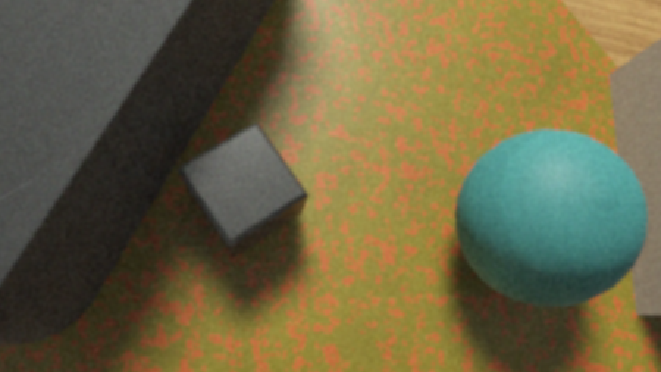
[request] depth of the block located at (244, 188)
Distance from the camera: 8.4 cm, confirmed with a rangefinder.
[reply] 8.4 cm
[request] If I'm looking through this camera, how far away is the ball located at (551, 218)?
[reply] 7.5 cm
